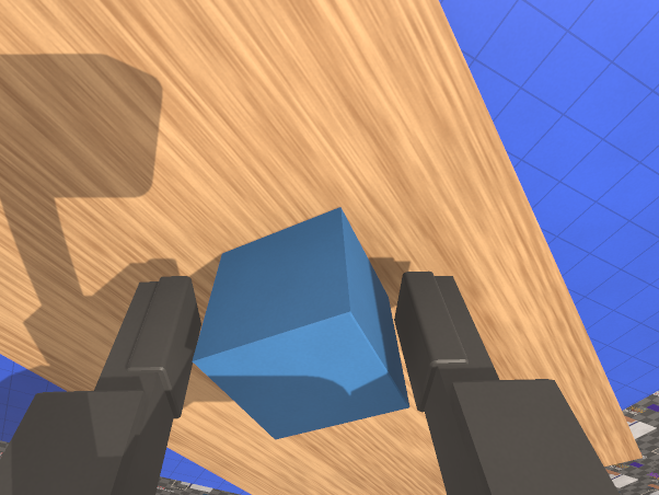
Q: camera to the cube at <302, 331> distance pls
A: ~10.1 cm
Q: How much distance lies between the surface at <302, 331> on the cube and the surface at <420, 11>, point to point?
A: ~8.1 cm
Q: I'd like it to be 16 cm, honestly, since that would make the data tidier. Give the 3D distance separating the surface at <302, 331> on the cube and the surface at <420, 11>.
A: ~8.1 cm
